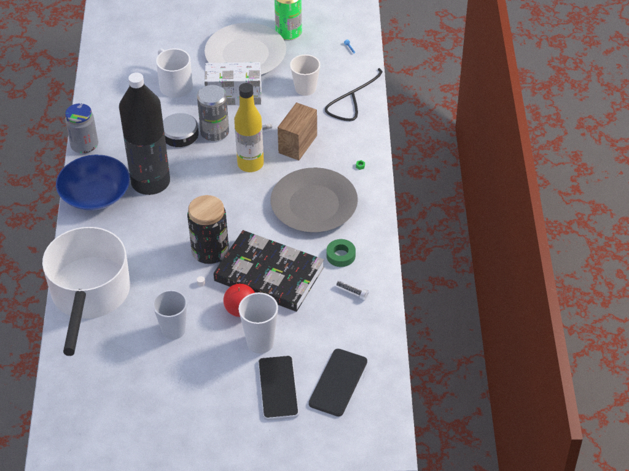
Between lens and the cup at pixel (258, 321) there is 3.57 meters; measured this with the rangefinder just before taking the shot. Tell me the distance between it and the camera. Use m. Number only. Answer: 3.57
